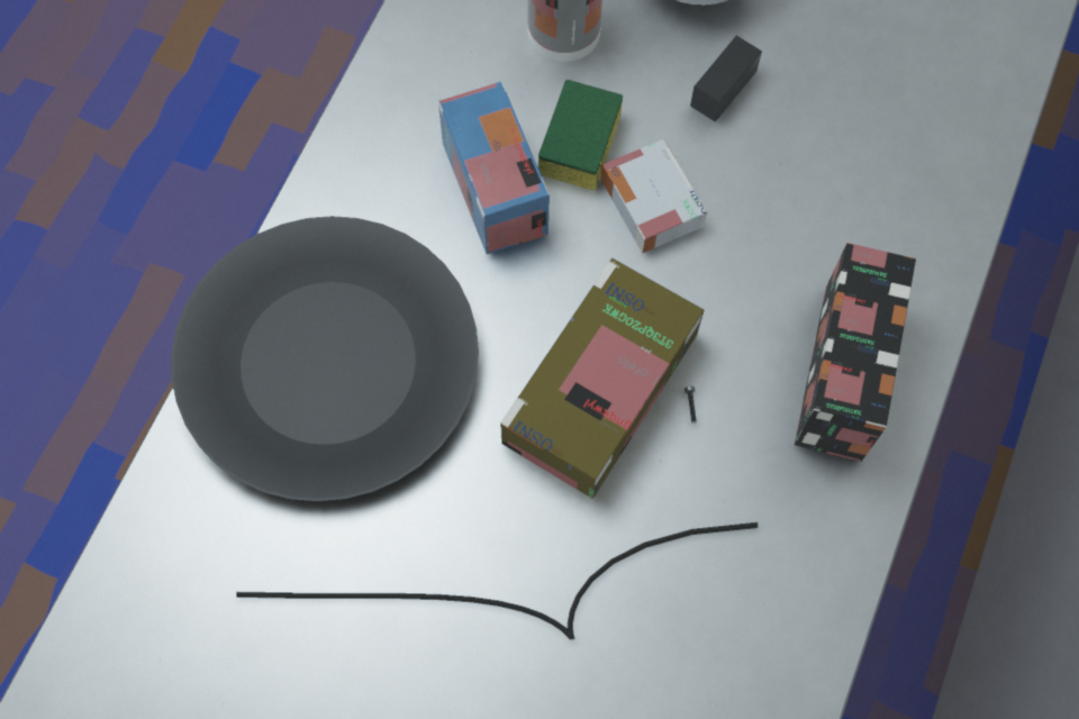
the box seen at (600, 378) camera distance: 1.18 m.
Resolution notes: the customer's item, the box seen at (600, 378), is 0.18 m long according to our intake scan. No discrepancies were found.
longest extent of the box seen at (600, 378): 0.18 m.
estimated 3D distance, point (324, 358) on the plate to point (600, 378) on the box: 0.24 m.
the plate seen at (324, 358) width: 0.26 m.
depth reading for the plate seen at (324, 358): 1.21 m.
